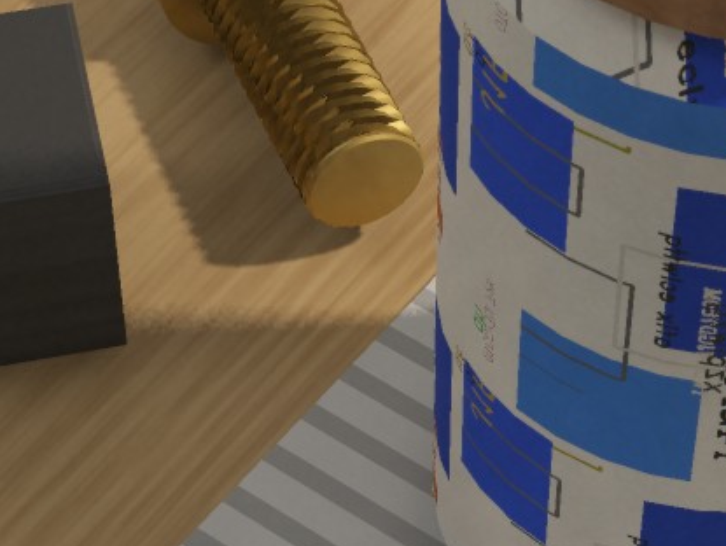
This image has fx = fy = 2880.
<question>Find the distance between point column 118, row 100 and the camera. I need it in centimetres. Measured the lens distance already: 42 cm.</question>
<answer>42 cm.</answer>
